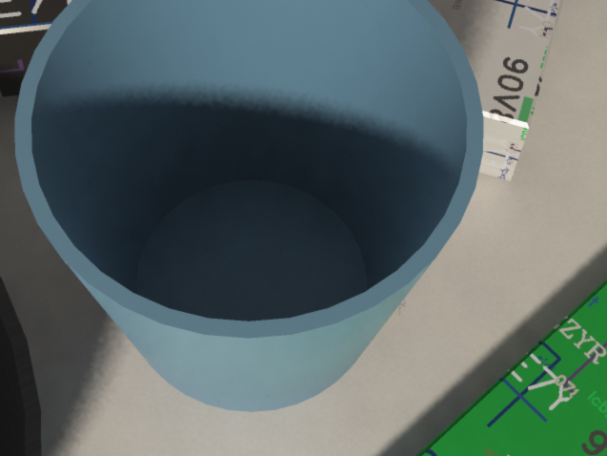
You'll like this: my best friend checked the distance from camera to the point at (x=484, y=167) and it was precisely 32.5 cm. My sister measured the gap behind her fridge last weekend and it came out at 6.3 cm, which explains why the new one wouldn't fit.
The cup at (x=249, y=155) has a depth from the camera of 31.4 cm.
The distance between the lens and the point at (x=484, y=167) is 32.5 cm.
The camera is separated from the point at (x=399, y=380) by 30.6 cm.
